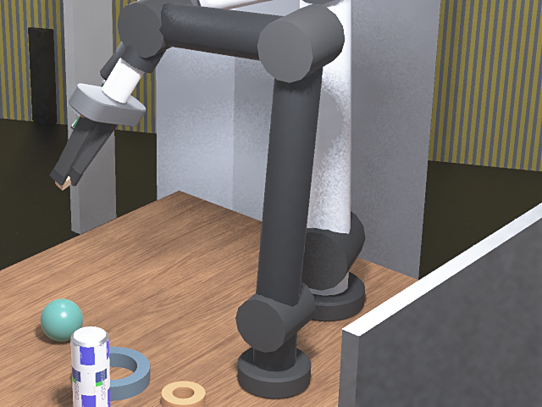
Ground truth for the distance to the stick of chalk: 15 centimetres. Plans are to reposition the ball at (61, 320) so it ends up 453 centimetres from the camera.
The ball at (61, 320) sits 215 centimetres from the camera.
